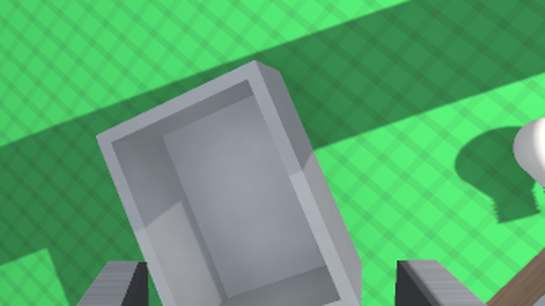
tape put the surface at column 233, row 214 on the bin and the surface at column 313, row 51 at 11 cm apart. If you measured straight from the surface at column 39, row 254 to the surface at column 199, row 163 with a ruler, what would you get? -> About 13.8 cm
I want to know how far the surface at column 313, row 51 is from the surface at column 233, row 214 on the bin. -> 11 cm
